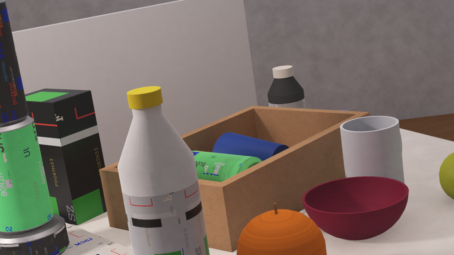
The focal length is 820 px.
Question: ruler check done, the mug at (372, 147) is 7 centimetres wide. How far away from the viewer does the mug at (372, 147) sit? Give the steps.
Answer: Physical span ≈ 7.0 cm (given)
Edges: (342, 152), (401, 148)
Span in pixels = √((401 − 342)² + (152 − 148)²) = 59 px
Depth = focal length × physical span / span in pixels = 820 × 7.0 / 59 = 97.3 cm
